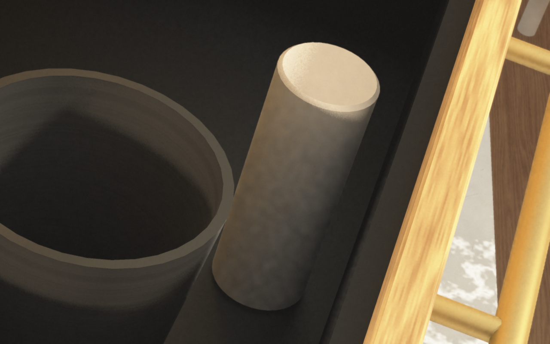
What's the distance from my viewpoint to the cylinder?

539mm

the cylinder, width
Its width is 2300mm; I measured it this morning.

2300mm can't be right. It looks like about 32mm.

